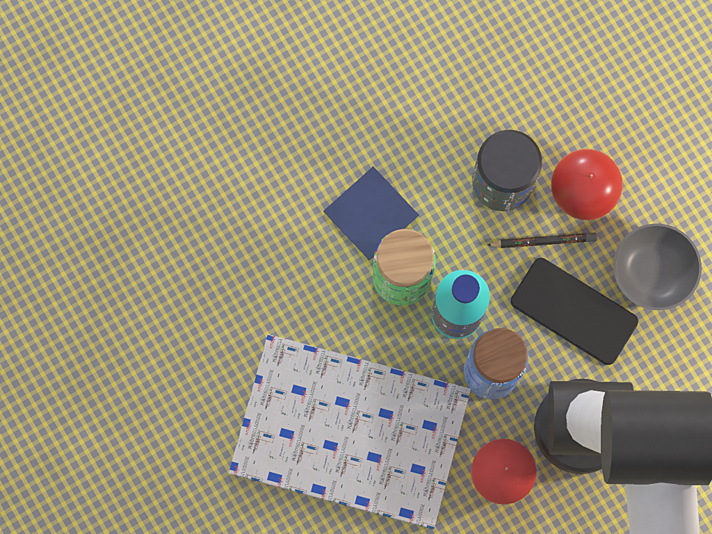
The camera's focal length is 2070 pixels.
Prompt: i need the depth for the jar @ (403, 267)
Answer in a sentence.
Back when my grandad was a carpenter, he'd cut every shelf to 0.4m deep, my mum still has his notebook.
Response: The jar @ (403, 267) sits 2.32m from the camera.

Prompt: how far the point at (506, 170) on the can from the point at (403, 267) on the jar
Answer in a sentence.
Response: The segment joining the point at (506, 170) on the can and the point at (403, 267) on the jar has a length of 0.17m.

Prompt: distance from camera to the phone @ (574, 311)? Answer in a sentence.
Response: The phone @ (574, 311) sits 2.43m from the camera.

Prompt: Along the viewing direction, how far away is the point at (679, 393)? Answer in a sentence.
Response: The distance from the camera to the point at (679, 393) is 1.8m.

